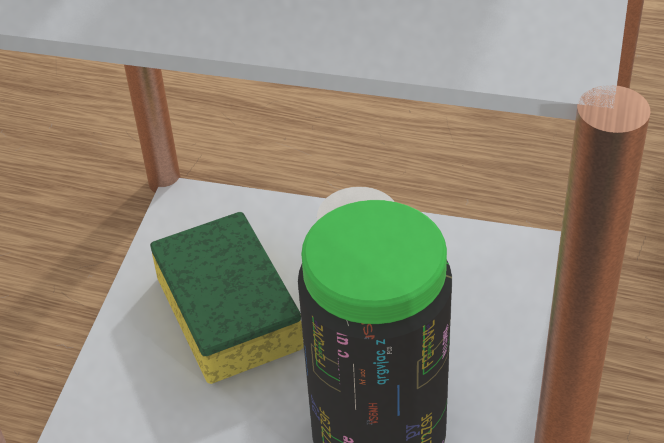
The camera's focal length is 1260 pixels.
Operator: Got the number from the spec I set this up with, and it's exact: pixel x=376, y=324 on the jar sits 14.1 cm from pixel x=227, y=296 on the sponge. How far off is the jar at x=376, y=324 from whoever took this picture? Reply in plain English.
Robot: 47.5 cm from the camera.
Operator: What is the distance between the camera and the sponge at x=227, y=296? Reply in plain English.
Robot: 59.9 cm from the camera.
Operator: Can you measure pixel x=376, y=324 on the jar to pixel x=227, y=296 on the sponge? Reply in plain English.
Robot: I get 14.1 cm.
